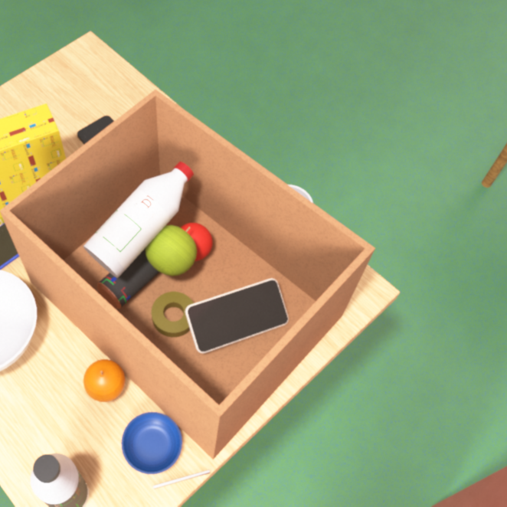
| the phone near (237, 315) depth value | 1035 mm |
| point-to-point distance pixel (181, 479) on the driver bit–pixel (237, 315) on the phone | 247 mm |
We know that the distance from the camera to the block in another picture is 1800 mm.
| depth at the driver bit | 939 mm |
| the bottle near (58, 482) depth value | 800 mm |
